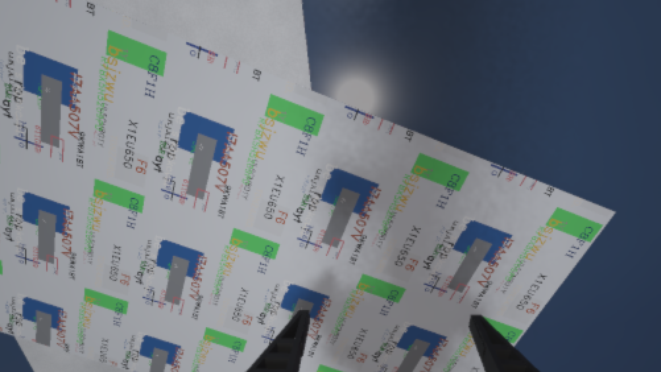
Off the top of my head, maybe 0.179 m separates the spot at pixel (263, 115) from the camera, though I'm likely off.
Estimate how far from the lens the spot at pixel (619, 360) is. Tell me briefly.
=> Approximately 0.18 m.
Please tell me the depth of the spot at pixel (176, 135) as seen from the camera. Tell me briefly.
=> That's 0.164 m.
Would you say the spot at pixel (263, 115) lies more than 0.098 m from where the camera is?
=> yes
